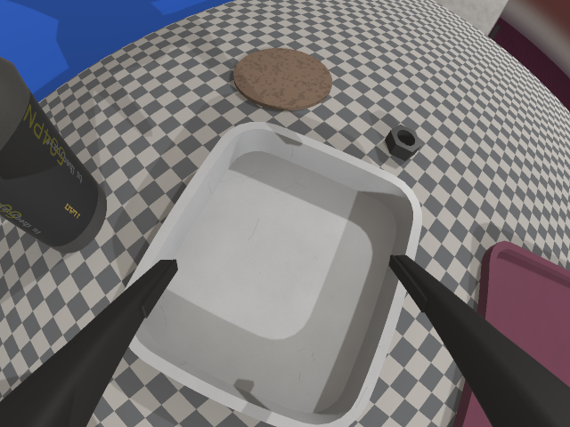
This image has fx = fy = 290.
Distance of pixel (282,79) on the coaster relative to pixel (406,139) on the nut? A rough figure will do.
around 0.12 m
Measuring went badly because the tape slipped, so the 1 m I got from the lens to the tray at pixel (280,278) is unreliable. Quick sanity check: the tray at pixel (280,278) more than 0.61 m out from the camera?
no
